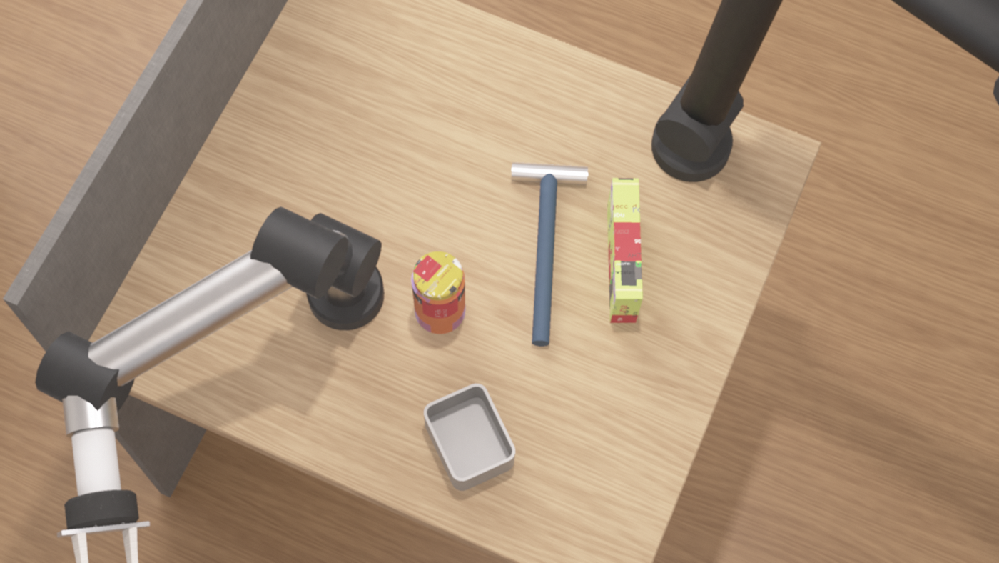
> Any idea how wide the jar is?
0.2 feet
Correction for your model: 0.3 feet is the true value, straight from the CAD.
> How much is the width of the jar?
0.3 feet
